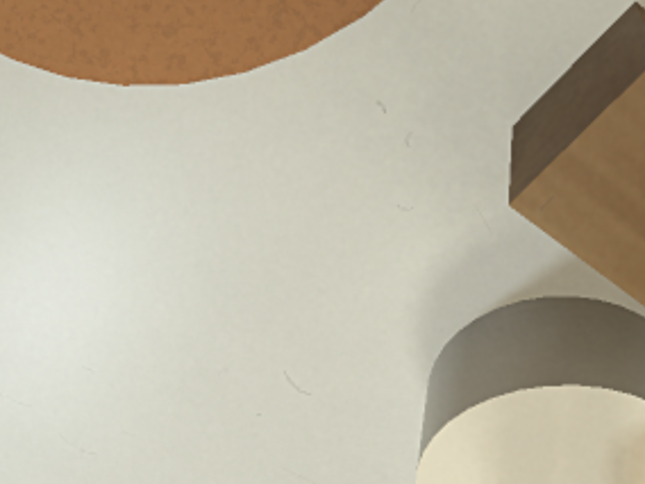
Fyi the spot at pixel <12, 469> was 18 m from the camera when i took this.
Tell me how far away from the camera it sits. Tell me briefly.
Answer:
That 18 m doesn't fit this picture. I'd estimate 17.6 cm.
